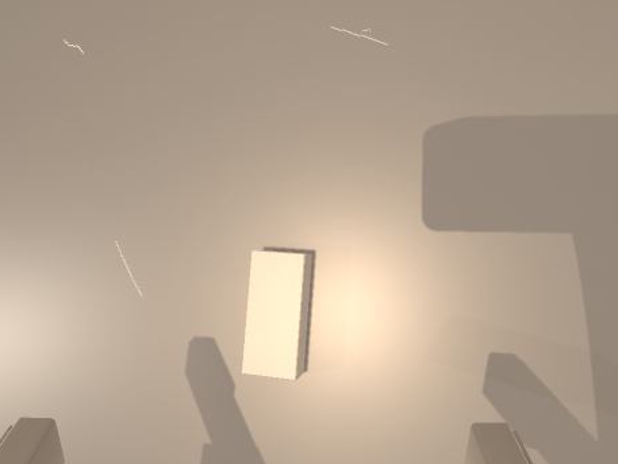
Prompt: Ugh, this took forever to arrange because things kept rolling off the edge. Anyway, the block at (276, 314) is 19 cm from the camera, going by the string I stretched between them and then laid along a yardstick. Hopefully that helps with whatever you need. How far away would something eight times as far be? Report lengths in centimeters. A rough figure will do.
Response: 152 cm

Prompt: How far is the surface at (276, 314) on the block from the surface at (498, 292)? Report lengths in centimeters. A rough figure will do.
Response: 8 cm

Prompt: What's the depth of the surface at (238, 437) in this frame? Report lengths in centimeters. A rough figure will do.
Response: 20 cm

